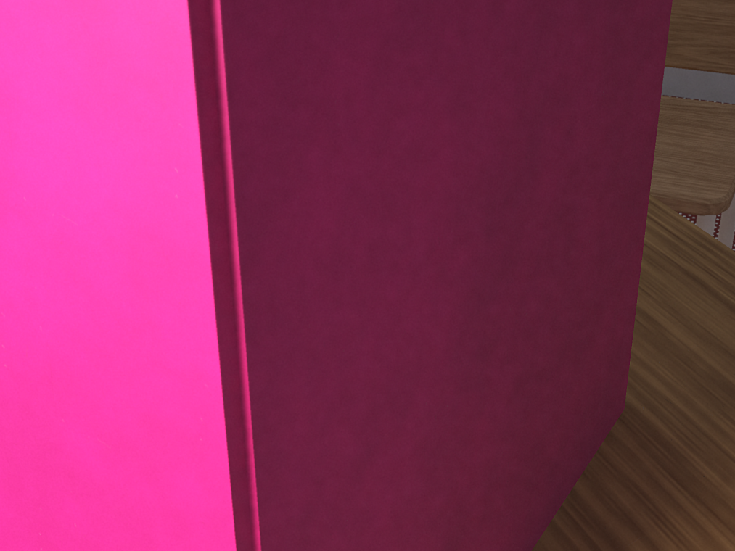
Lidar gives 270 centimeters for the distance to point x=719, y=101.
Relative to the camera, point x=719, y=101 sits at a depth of 270 centimeters.
